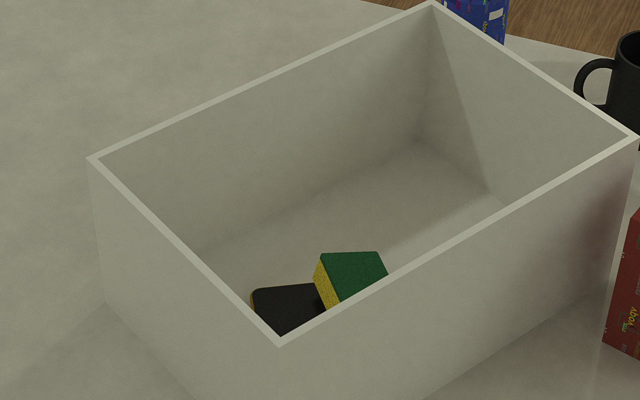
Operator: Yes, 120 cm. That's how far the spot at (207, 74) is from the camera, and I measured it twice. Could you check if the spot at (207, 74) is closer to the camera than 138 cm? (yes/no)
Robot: yes
